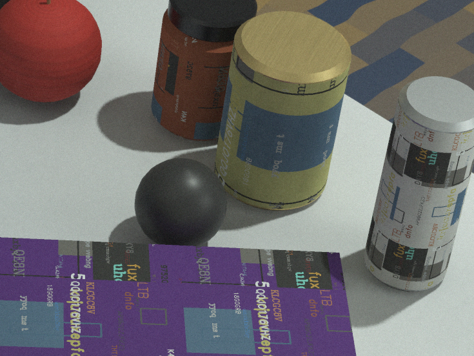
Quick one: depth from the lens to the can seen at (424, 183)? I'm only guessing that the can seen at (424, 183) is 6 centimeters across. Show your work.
True size ≈ 5.2 cm
Edges: (382, 173), (465, 194)
Size in pixels = sqrt((465 - 382)^2 + (194 - 173)^2) = 86 px
Focal length ≈ 2120 px
Depth = focal length * true size / size in pixels = 2120 * 5.2 / 86 = 128.2 cm
